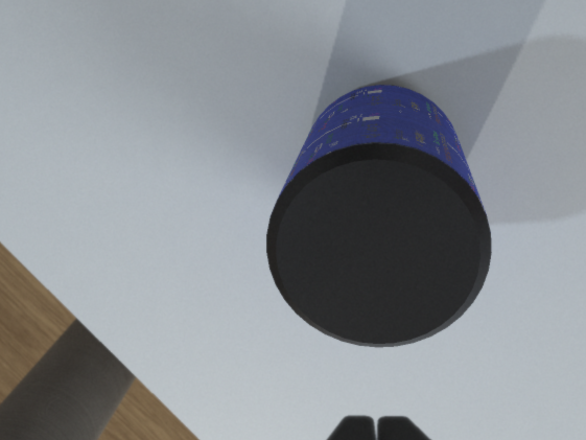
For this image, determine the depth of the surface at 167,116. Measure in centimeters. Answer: 31.5 cm
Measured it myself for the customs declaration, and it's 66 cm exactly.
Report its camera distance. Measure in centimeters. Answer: 66 cm
